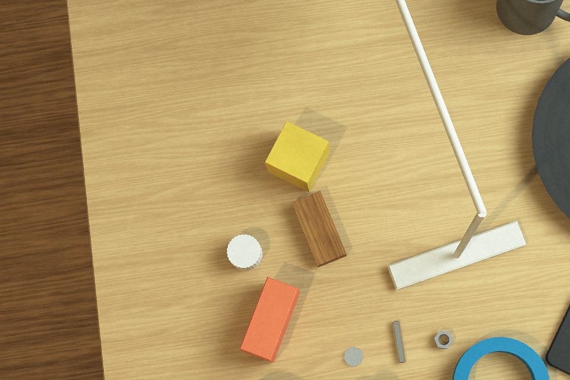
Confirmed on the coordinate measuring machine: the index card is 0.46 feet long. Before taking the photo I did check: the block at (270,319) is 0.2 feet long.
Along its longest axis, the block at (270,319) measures 0.2 feet.
